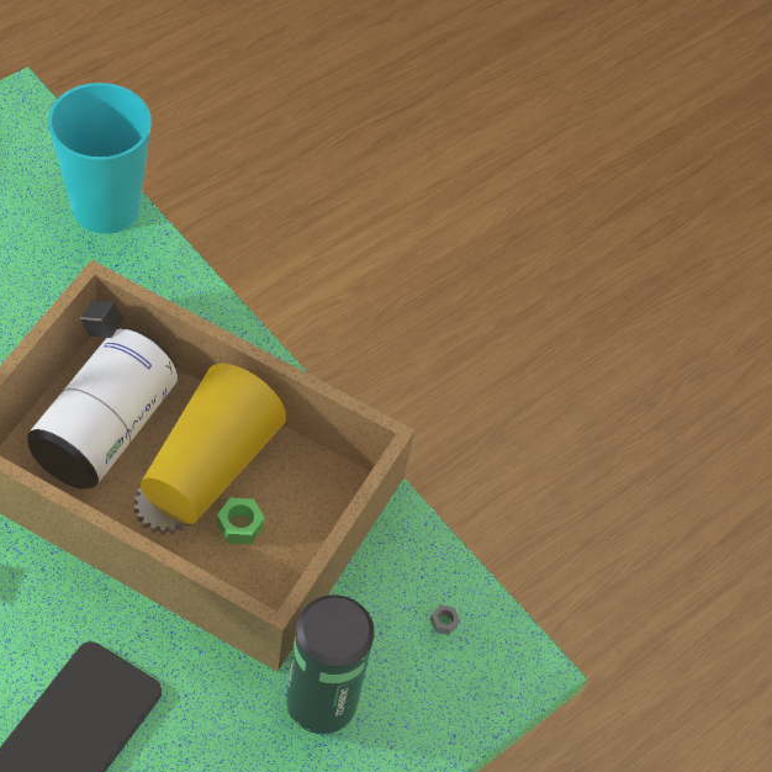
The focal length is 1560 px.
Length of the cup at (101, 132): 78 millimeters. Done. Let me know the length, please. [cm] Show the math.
Real span = 7.8 cm (as stated)
Answer: 7.8 cm
